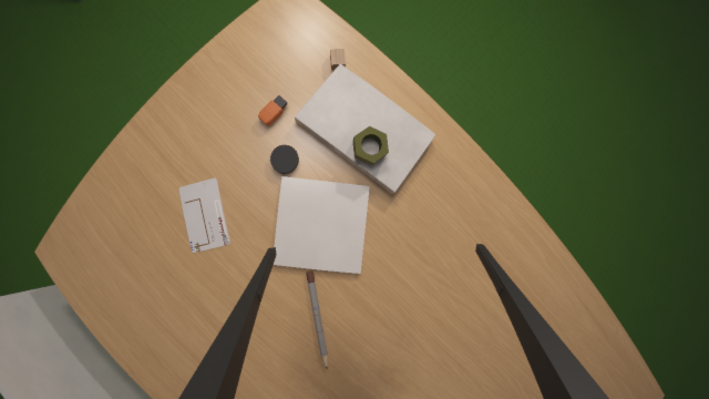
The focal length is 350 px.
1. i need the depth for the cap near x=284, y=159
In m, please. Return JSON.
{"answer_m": 0.414}
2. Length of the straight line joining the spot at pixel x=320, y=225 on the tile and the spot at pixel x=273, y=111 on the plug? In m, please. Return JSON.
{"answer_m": 0.153}
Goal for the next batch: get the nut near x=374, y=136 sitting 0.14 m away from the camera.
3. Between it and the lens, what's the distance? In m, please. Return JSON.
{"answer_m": 0.405}
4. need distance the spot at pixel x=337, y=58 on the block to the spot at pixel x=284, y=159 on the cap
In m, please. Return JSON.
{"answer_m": 0.149}
